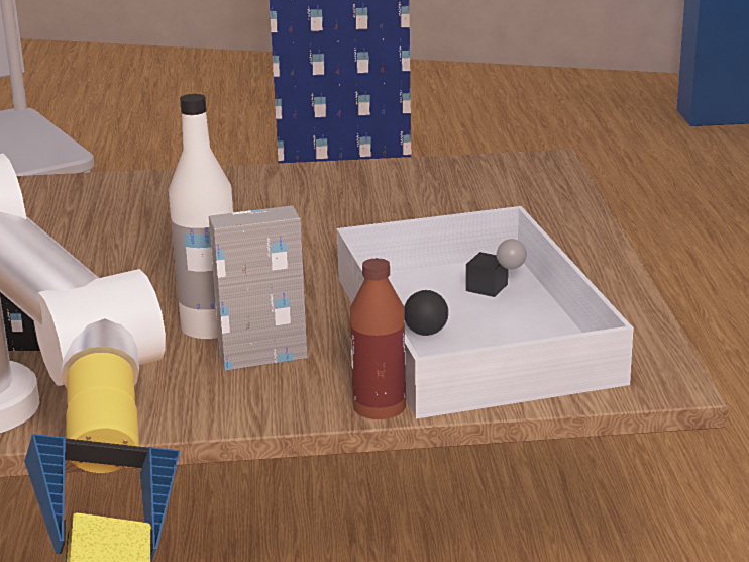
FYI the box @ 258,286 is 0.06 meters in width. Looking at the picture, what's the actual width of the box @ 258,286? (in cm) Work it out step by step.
True span = 6.0 cm (as stated)
No estimate is needed, so the answer is 6.0 cm.
